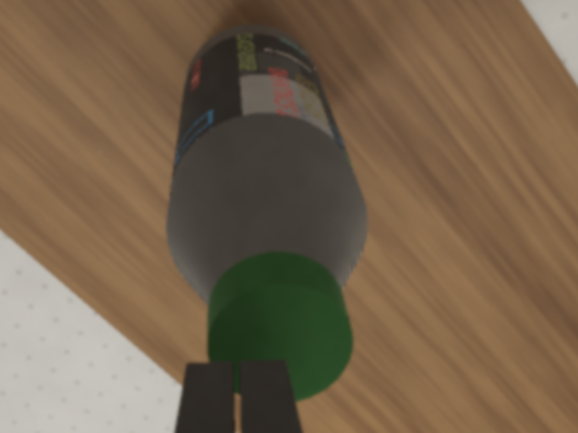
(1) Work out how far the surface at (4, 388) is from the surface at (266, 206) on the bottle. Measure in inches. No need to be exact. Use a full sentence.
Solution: The direct distance between the surface at (266, 206) on the bottle and the surface at (4, 388) works out to 10 inches.
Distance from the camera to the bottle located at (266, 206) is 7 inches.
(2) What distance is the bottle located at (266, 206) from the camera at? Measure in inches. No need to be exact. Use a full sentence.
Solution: The distance between the lens and the bottle located at (266, 206) is 7 inches.
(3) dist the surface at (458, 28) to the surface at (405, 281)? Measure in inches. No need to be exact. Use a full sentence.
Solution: Taking depth into account, the surface at (458, 28) and the surface at (405, 281) are 4 inches apart.
